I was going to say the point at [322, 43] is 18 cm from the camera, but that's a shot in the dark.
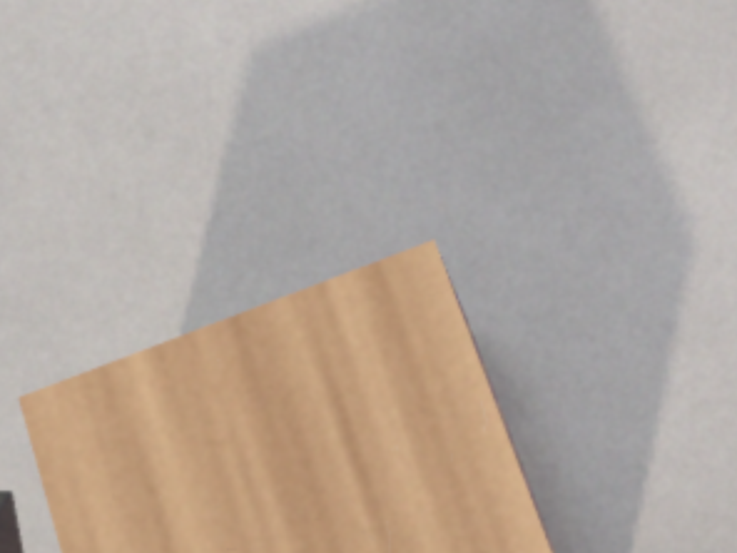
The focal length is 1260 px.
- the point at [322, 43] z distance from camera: 24.7 cm
